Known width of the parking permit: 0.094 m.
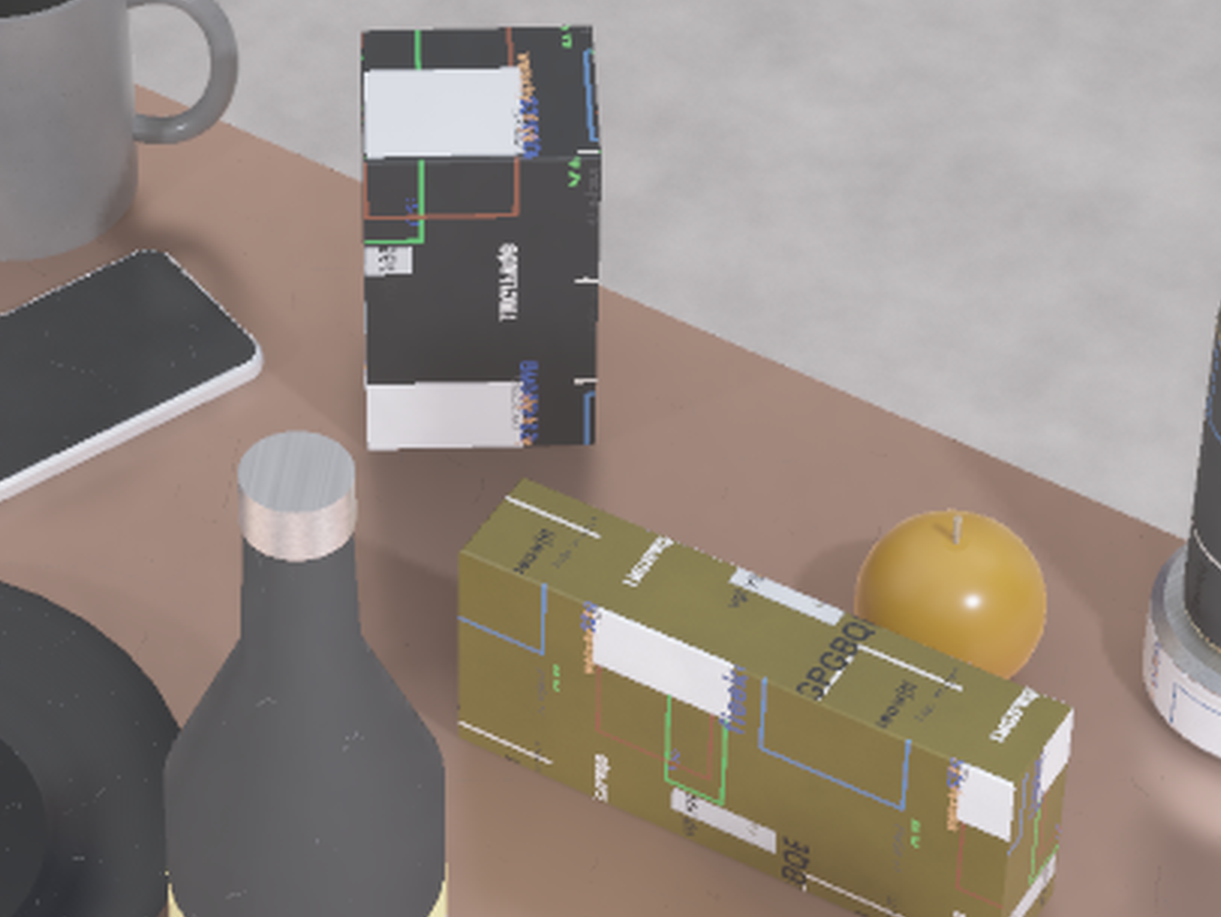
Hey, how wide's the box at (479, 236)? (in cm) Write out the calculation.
Distance ≈ 183.6 cm
Endpoints: (365, 237), (596, 237)
Apparent size = 596 - 365 = 231 px
Focal length ≈ 5750 px
True size = distance * apparent size / focal length = 183.6 * 231 / 5750 = 7.4 cm
